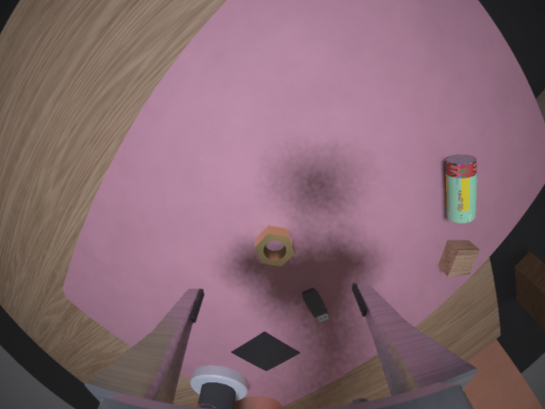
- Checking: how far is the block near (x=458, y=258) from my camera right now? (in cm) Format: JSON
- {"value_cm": 23.2}
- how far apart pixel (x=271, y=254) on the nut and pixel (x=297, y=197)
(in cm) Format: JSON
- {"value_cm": 6}
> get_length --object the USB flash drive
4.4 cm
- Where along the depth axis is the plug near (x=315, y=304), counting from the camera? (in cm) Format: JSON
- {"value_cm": 27}
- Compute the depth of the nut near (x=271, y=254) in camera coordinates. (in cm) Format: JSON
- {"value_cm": 24.6}
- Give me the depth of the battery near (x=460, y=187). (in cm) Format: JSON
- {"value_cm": 19.8}
